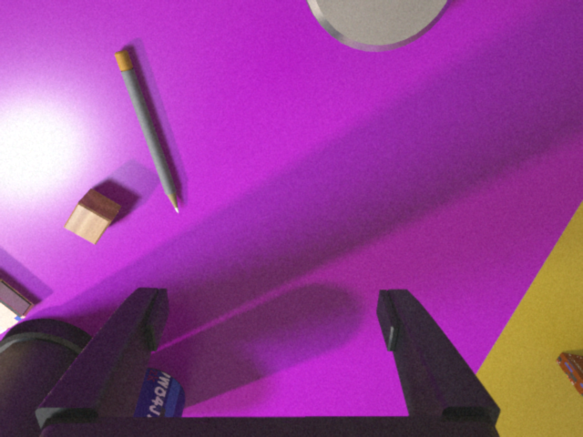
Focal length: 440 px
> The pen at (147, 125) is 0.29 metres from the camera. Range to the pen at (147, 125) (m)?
From what you told me, 0.29 metres.
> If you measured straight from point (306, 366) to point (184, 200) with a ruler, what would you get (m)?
I get 0.194 metres.
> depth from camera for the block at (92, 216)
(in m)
That's 0.303 metres.
